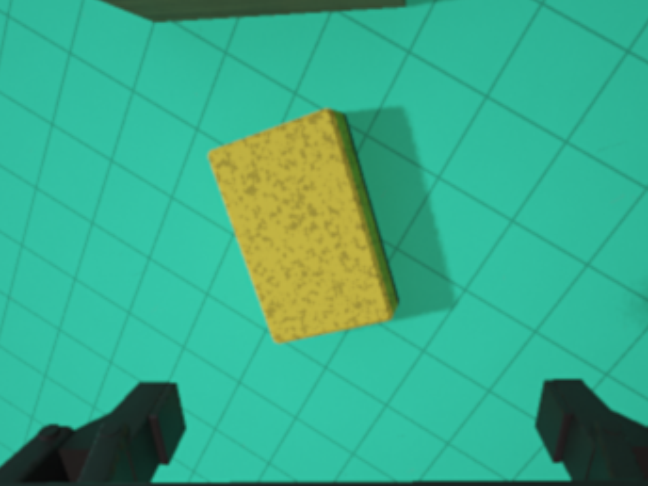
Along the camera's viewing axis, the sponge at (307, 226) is 231 mm out.
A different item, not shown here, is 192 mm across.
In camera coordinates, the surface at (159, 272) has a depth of 294 mm.
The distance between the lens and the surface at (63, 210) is 305 mm.
